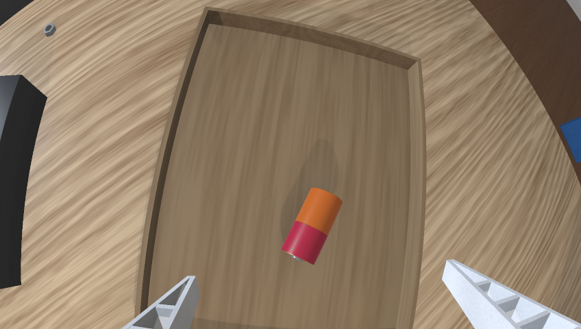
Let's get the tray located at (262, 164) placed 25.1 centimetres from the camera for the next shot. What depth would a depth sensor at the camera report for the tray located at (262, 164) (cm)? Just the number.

22.3

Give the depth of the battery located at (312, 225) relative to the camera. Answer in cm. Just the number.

19.4

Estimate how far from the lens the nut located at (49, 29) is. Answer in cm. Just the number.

21.3

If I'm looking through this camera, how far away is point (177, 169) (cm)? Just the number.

21

